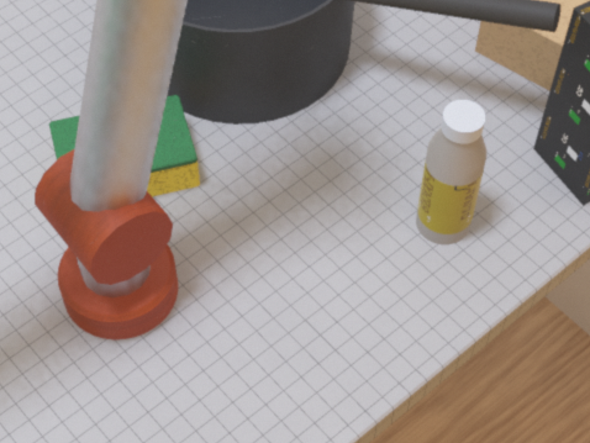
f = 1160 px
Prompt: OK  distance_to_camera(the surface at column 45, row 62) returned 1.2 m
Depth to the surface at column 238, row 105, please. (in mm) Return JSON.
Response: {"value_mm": 1130}

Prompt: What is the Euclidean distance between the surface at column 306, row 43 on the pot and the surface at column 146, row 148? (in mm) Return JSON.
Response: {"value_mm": 274}

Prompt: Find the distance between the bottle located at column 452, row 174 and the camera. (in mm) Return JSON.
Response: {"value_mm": 987}

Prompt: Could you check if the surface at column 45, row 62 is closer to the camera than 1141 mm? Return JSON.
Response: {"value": false}

